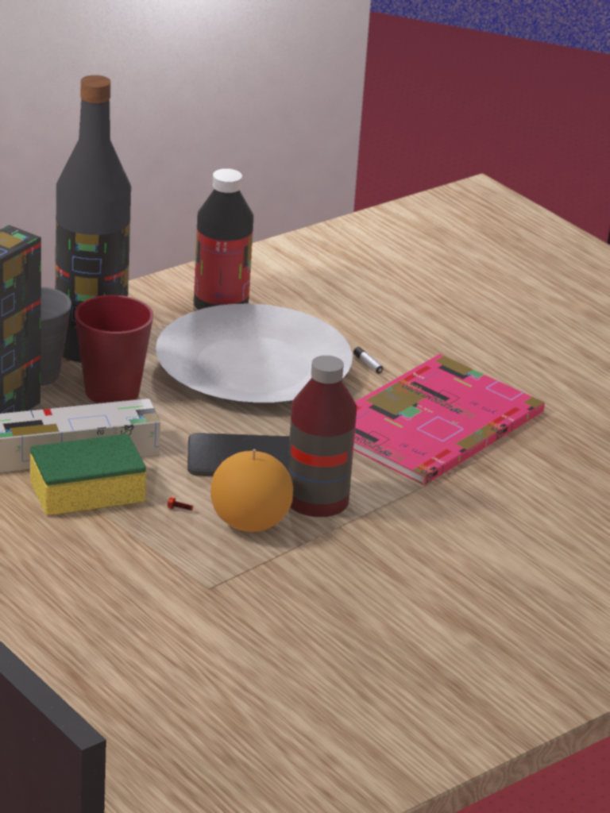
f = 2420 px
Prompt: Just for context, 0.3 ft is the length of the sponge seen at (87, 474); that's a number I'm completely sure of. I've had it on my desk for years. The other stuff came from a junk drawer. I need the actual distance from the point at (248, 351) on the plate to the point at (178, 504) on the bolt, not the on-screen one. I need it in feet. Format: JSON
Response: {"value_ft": 0.8}

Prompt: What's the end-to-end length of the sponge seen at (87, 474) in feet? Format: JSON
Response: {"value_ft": 0.3}

